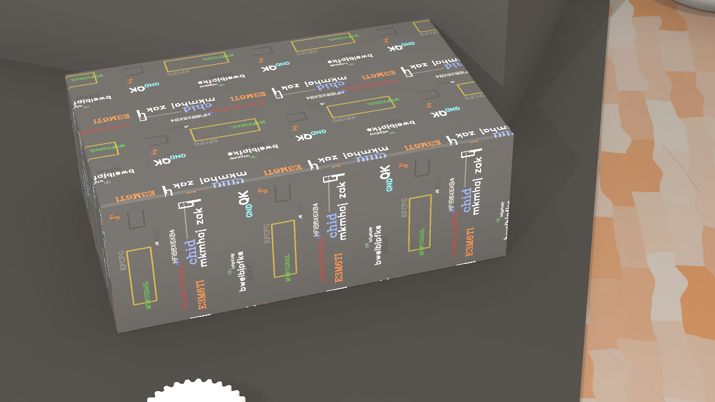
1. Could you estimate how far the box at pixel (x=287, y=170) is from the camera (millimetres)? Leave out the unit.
539
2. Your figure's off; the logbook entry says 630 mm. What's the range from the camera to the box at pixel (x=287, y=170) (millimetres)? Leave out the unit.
630
